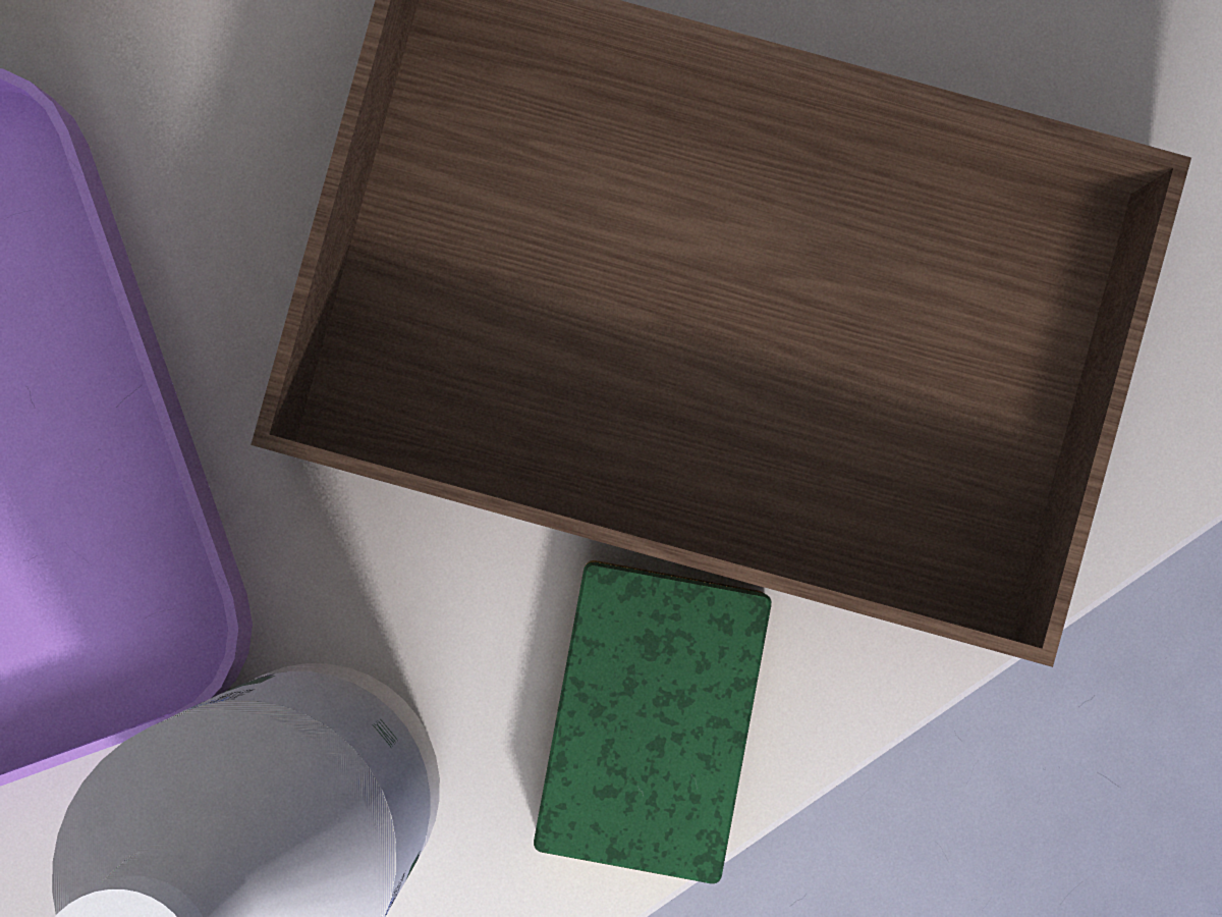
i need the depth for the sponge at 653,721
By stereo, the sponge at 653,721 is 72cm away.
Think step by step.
Depth ≈ 72.0 cm (given)
There's nothing to calculate: the depth is 72.0 cm.
